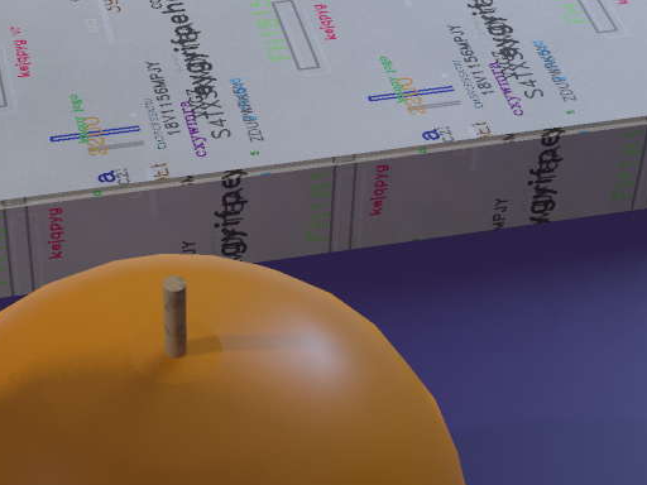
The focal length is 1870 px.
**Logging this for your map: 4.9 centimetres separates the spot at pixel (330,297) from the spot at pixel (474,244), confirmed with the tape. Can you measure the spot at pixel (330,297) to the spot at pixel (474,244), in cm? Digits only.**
4.9

